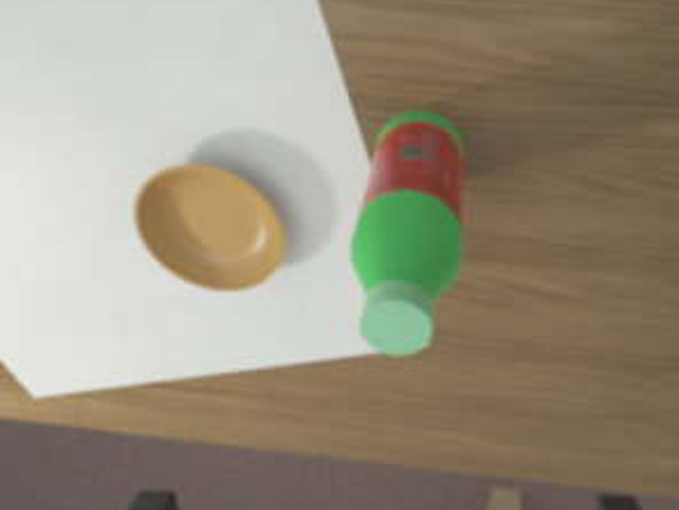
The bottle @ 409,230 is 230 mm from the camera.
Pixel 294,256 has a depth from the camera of 390 mm.
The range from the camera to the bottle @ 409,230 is 230 mm.
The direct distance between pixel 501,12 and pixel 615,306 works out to 204 mm.
